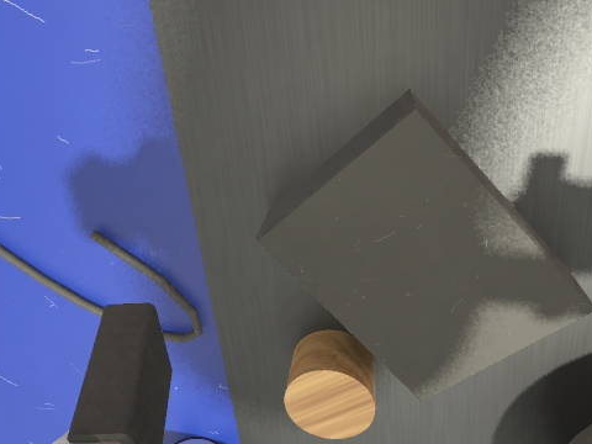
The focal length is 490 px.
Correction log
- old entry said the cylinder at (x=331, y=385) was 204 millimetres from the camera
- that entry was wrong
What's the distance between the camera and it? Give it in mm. 181 millimetres or so.
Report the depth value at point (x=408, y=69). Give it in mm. Somewhere near 154 millimetres.
